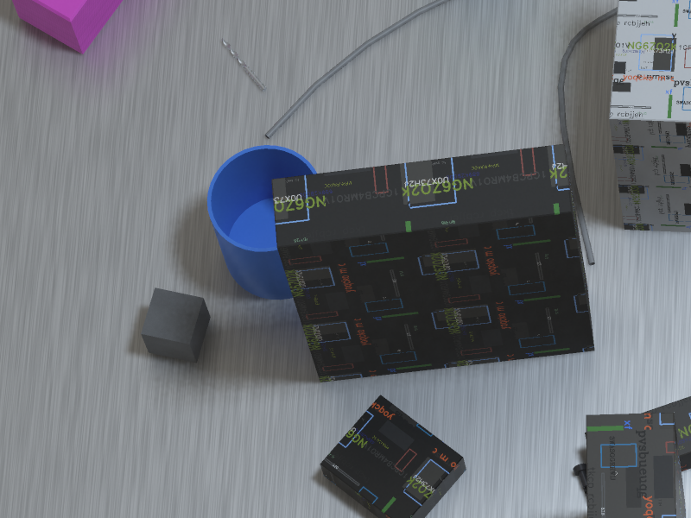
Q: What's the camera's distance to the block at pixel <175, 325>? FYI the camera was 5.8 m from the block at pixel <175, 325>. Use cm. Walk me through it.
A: Distance from the camera = 580.0 cm (from the question)
No estimate is needed, so the answer is 580.0 cm.
